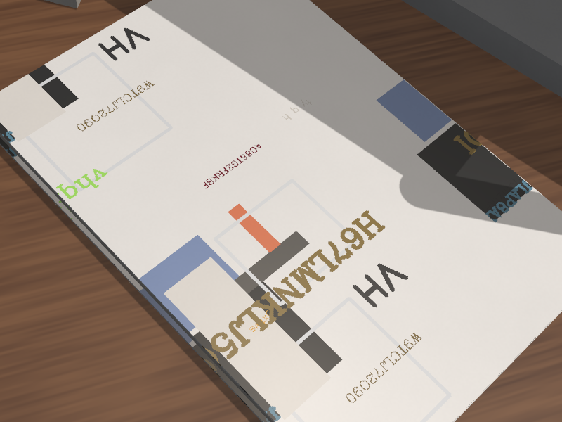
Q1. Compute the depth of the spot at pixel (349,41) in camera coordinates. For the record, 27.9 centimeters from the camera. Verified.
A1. According to the information above, 27.9 centimeters.

